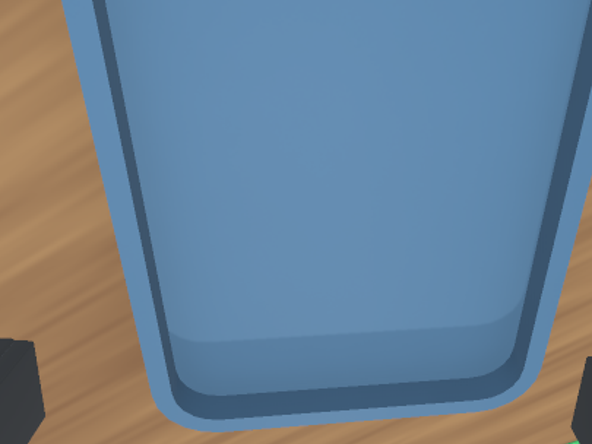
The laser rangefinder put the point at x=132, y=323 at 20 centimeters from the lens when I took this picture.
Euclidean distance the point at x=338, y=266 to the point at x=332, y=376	4.5 centimeters
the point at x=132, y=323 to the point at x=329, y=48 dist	10.4 centimeters
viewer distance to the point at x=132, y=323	20 centimeters
